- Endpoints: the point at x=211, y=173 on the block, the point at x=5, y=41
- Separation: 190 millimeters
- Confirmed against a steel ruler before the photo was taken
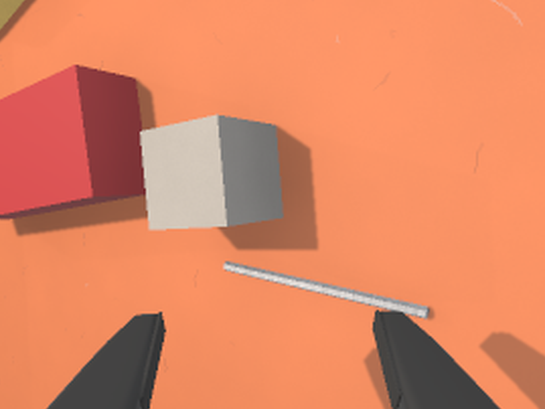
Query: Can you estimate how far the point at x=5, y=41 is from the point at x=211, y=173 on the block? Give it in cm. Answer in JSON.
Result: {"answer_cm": 19}
